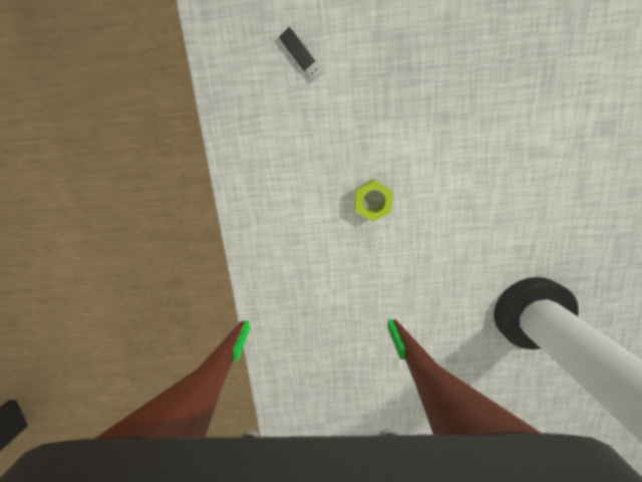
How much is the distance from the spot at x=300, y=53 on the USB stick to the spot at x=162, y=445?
32.4 cm.
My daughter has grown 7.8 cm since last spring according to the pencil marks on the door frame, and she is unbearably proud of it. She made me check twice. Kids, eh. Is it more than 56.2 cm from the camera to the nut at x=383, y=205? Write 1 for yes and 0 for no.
0
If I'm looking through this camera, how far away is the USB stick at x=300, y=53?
29.8 cm.
